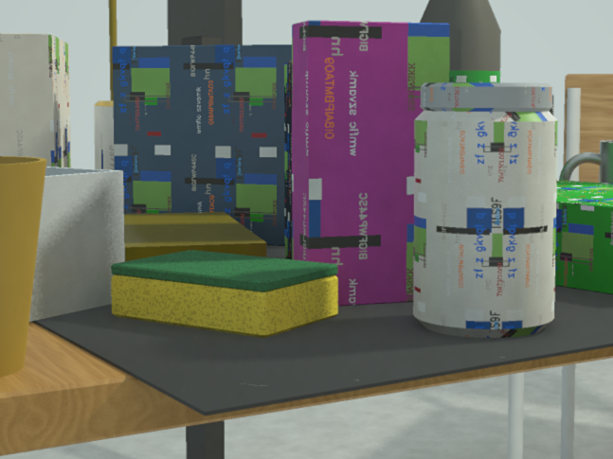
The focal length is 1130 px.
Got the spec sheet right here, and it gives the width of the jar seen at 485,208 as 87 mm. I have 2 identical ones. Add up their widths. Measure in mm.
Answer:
Going by the figure you gave, it's 174 mm.
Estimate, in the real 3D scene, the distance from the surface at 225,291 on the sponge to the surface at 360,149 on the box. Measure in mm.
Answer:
Straight-line distance, the surface at 225,291 on the sponge to the surface at 360,149 on the box: 151 mm.
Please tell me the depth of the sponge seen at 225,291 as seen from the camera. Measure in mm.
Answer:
Along the camera's viewing axis, the sponge seen at 225,291 is 697 mm out.
